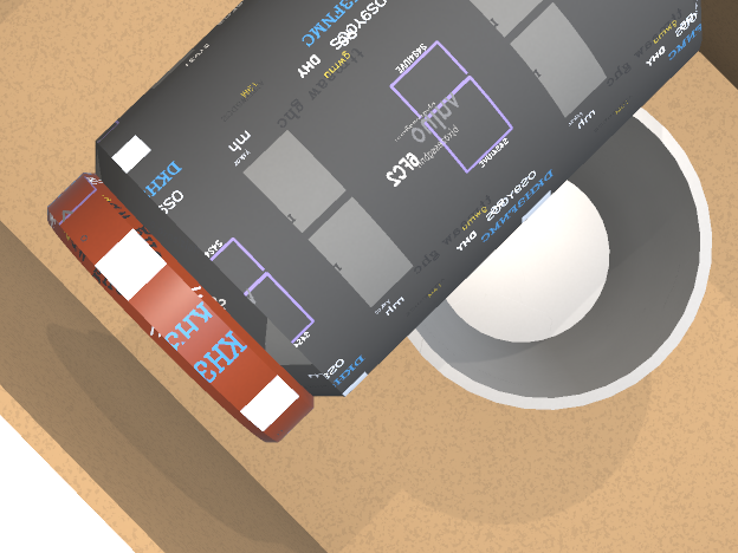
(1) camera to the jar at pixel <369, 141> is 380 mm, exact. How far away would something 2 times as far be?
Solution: 760 mm
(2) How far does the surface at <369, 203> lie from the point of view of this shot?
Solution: 382 mm
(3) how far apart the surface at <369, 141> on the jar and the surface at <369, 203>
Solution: 15 mm
